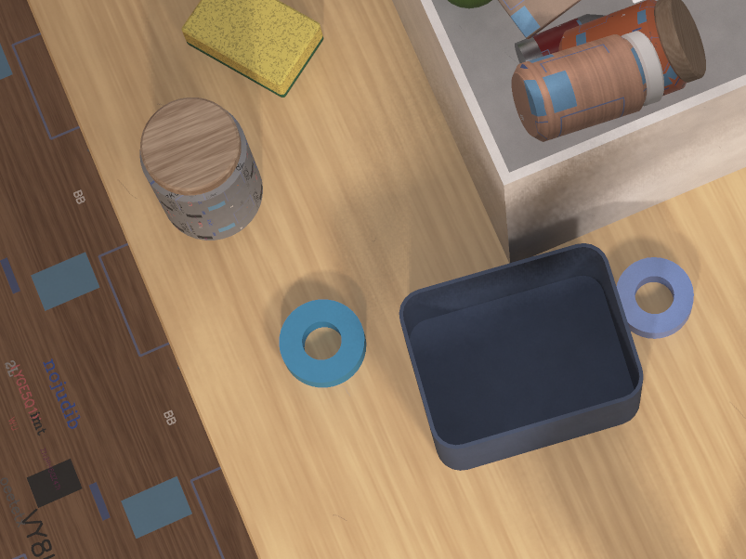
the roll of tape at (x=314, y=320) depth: 195 cm.
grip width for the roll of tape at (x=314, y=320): 7 cm.
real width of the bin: 18 cm.
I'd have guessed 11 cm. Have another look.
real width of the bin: 18 cm.
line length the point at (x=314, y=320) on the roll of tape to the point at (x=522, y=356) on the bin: 17 cm.
